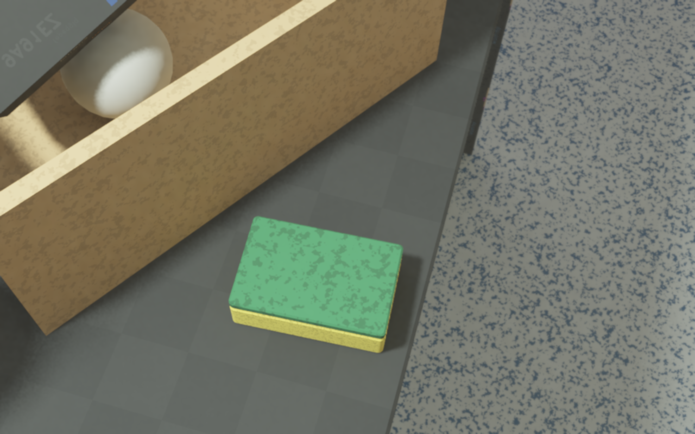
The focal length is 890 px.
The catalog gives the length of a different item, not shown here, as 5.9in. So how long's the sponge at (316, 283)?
roughly 3.4in

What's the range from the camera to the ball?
roughly 20in

